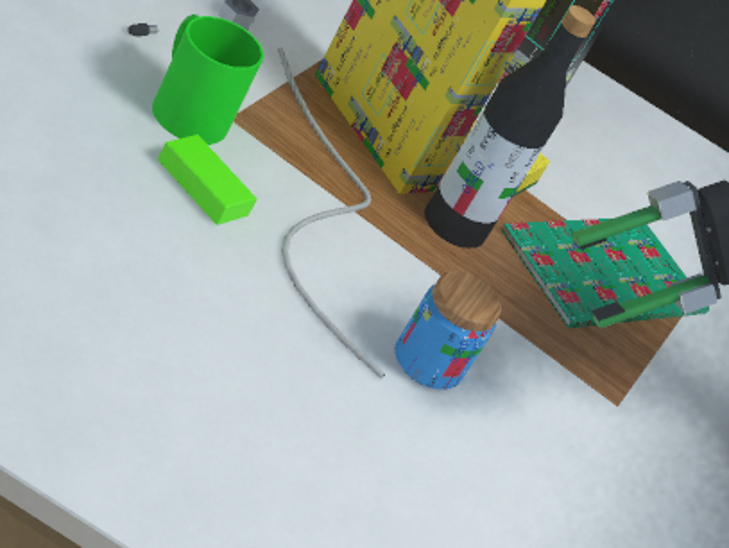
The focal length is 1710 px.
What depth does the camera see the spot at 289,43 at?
Roughly 6.6 feet from the viewpoint.
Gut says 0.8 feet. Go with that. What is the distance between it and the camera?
Estimated at 6.6 feet.
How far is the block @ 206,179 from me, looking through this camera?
I'd say 5.7 feet.
